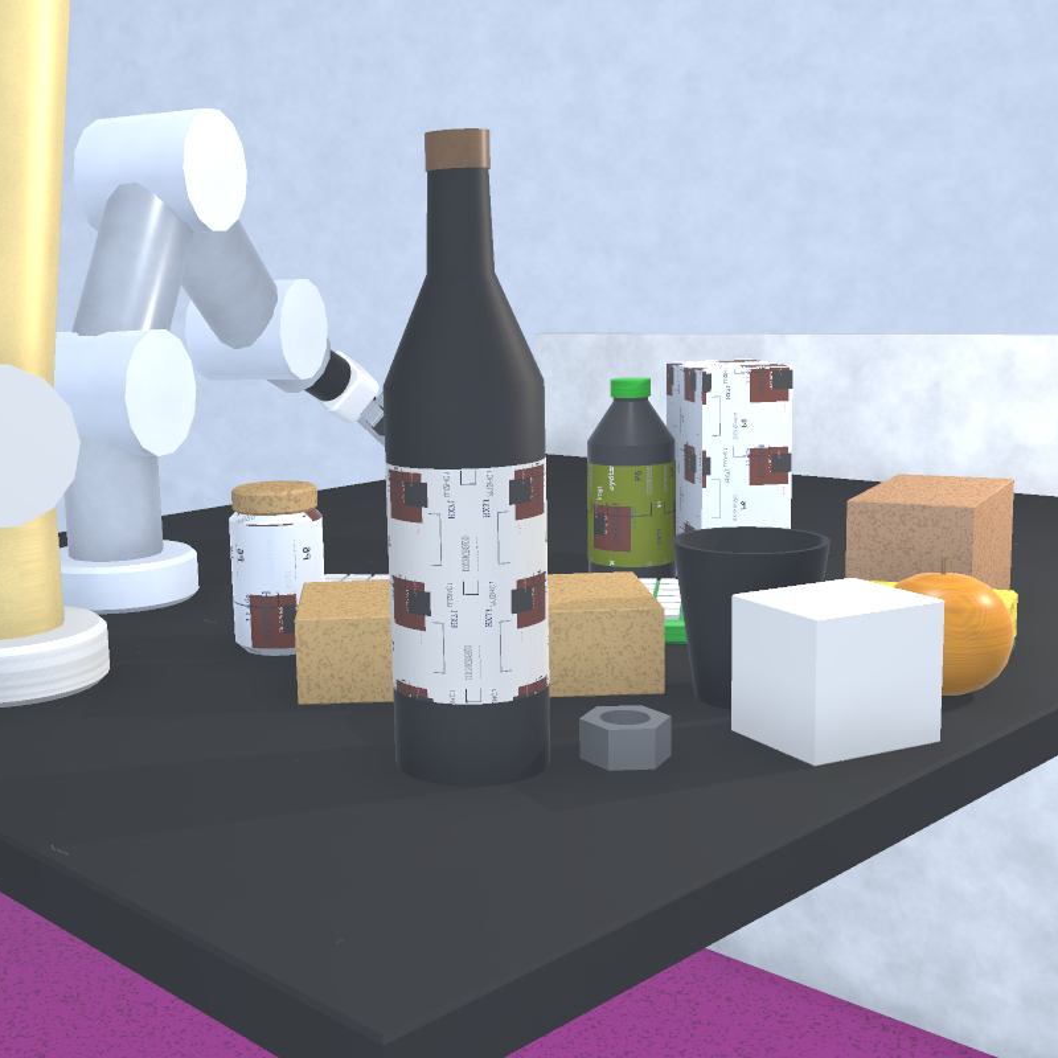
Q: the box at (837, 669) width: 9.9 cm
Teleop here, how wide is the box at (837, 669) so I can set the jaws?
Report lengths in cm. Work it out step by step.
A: Physical span = 9.9 cm, as given
No estimate is needed, so the answer is 9.9 cm.
